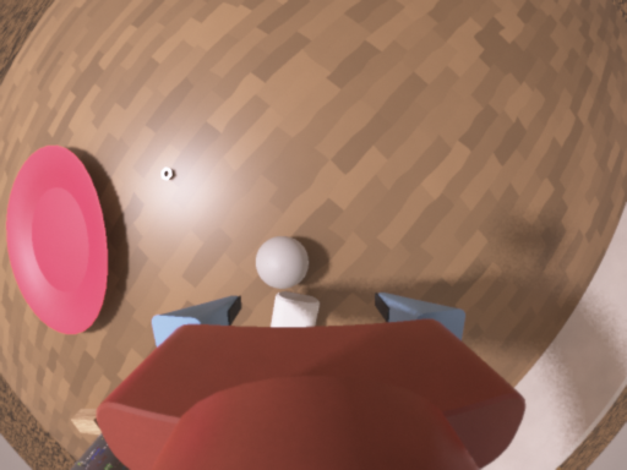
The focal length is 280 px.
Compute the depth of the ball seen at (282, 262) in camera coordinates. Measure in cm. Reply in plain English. Roughly 19 centimetres from the viewpoint.
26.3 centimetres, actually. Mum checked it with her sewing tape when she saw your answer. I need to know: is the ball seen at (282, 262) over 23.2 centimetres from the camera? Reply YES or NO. YES
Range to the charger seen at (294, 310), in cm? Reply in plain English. It's 29.4 centimetres away.
